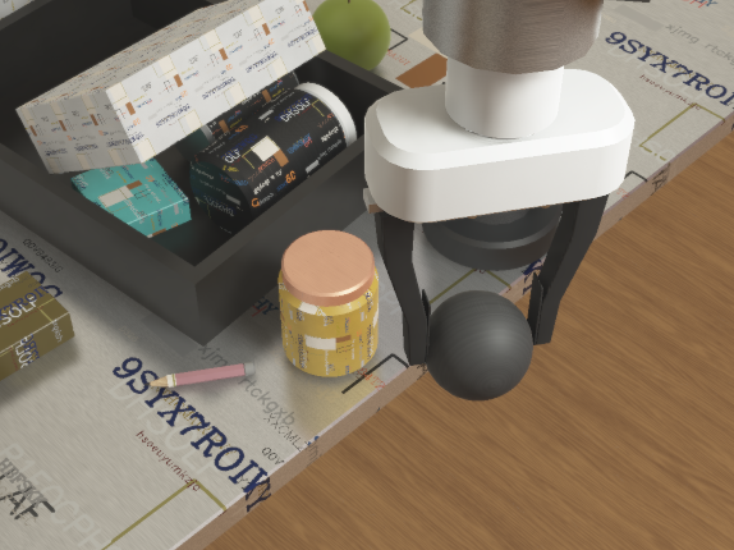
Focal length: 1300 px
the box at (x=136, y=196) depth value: 45.7 in
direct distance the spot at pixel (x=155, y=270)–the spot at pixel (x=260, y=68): 7.8 in
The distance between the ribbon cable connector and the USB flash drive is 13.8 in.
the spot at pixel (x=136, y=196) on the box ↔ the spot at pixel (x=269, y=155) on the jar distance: 5.2 in
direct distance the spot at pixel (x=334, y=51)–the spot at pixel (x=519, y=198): 29.5 in
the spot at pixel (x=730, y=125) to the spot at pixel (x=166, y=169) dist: 22.1 in
